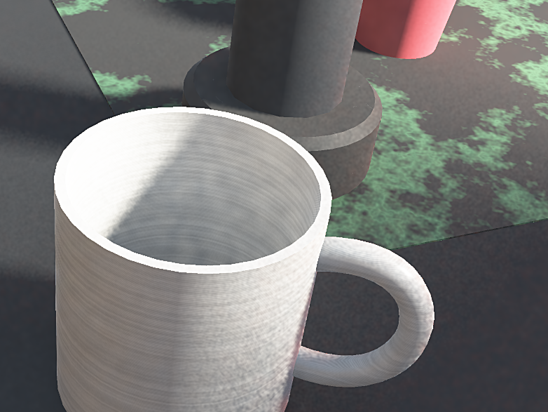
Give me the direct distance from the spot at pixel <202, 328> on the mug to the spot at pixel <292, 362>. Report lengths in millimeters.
50
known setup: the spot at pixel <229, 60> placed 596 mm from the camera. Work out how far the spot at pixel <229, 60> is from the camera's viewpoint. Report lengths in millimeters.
596
